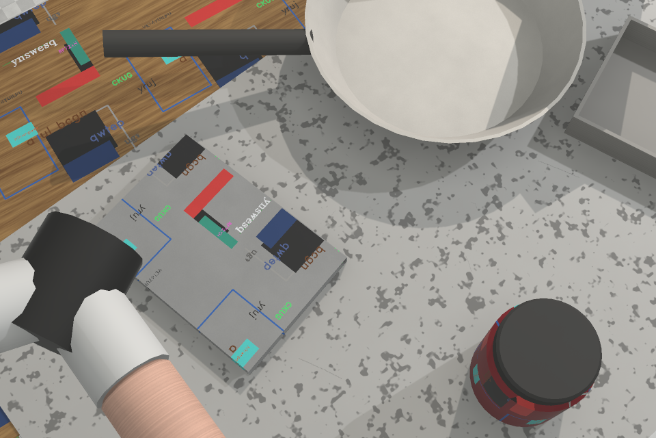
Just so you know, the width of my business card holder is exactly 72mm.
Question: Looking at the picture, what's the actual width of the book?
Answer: roughly 119mm

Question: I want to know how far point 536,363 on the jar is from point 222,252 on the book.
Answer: roughly 259mm

